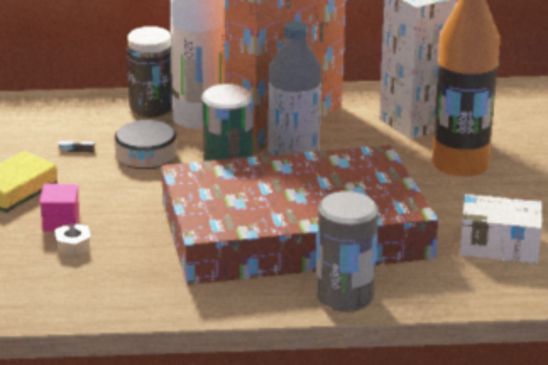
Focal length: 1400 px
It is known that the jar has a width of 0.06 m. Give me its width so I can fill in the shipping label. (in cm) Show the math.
True size: about 6.0 cm, as given
There's nothing to calculate: the width is 6.0 cm.
